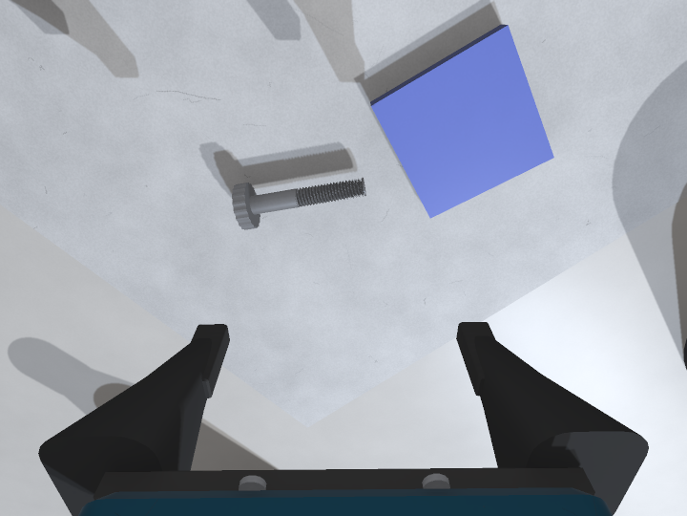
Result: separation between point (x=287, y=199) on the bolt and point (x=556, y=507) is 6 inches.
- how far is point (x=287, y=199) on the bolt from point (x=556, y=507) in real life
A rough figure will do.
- Going straight from point (x=287, y=199) on the bolt to point (x=556, y=507) covers 6 inches.
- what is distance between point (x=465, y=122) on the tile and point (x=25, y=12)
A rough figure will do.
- Measured point to point, point (x=465, y=122) on the tile and point (x=25, y=12) are 7 inches apart.
